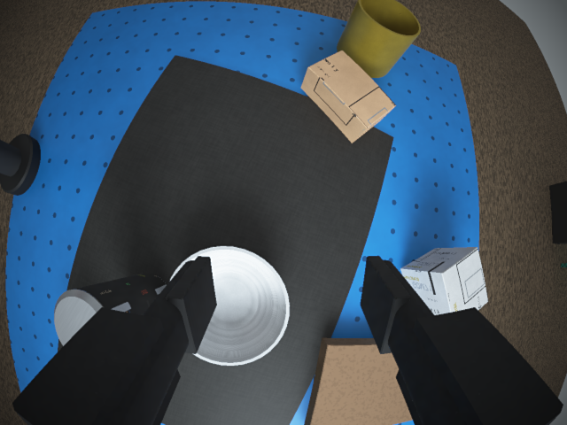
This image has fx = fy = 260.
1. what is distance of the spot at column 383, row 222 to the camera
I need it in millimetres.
290 mm
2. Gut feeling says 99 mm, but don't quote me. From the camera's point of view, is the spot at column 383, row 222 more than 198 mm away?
Yes
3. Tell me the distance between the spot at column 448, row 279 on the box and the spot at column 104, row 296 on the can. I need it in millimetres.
290 mm
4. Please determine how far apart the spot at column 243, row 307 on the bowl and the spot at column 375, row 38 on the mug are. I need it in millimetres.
346 mm
